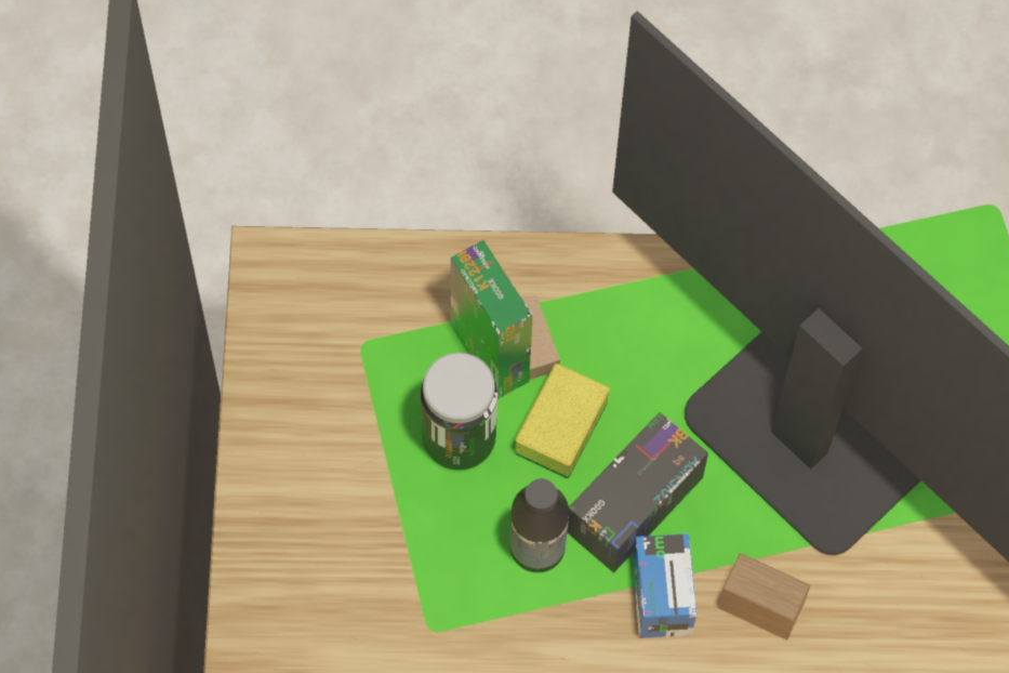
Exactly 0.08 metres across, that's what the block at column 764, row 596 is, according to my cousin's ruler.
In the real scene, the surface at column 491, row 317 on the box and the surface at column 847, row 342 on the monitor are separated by 0.37 metres, point to point.
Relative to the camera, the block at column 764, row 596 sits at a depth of 2.86 metres.
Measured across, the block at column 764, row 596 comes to 0.08 metres.
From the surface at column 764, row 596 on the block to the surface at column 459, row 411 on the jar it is 0.36 metres.
